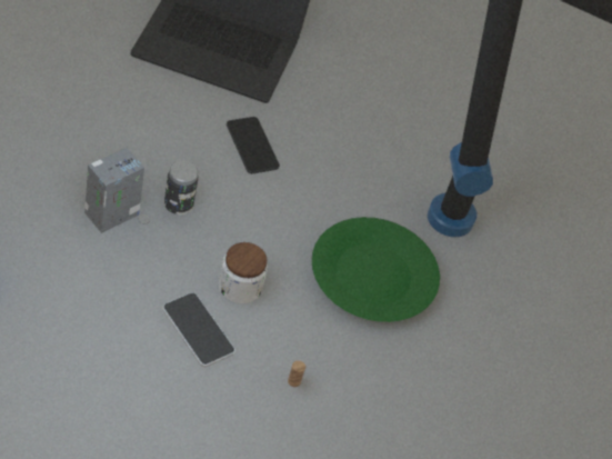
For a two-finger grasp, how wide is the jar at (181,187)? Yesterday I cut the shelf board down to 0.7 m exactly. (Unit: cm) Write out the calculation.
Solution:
Distance from the camera ≈ 266.3 cm
Edges: (167, 185), (195, 189)
Size in the image = √((195 − 167)² + (189 − 185)²) = 28 px
Focal length ≈ 1330 px
Actual size = distance from the camera × size in the image ÷ focal length = 266.3 × 28 ÷ 1330 = 5.6 cm
